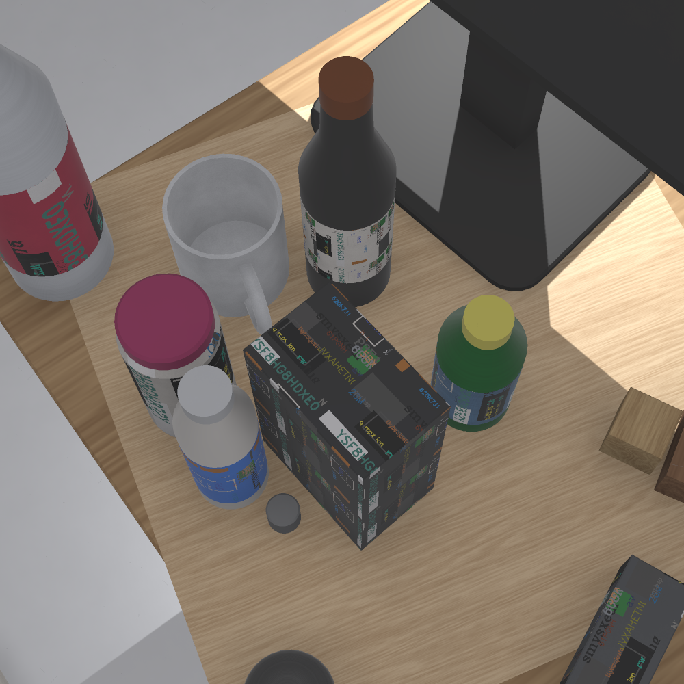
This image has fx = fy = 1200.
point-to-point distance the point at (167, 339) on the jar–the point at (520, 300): 278mm
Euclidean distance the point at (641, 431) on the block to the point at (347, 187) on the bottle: 248mm
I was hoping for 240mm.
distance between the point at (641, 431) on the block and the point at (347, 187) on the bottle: 248mm
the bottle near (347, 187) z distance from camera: 707mm
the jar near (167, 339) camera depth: 689mm
